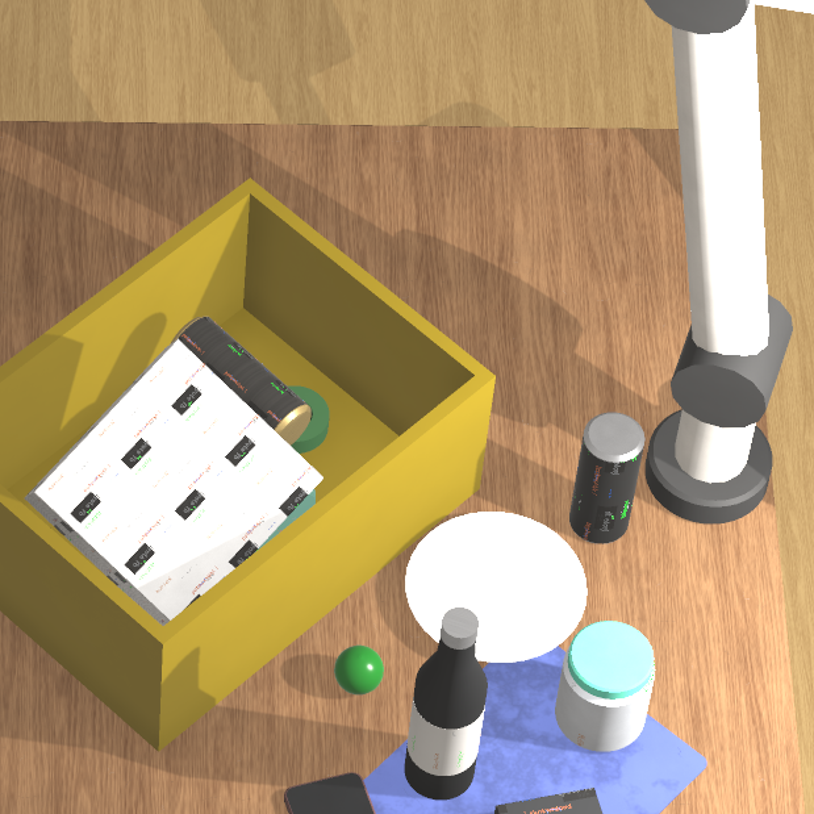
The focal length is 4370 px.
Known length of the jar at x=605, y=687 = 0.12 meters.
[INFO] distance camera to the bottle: 3.78 meters
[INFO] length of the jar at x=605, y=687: 0.12 meters
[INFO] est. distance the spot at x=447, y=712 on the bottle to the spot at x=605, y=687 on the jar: 0.16 meters
